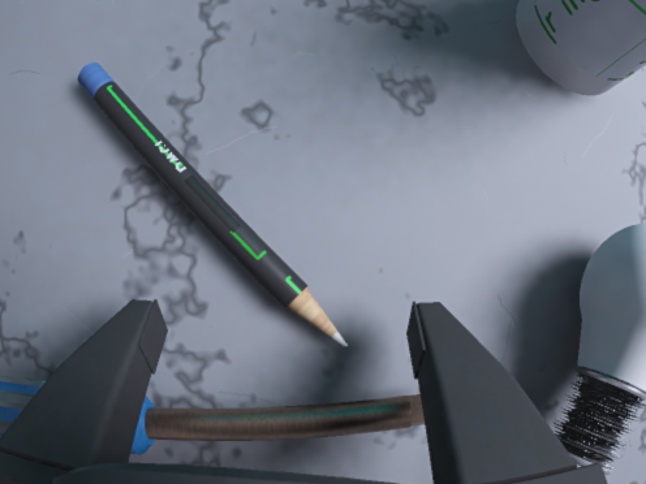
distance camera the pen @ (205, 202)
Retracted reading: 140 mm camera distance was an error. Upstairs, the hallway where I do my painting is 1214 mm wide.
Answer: 117 mm.
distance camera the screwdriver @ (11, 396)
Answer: 100 mm.
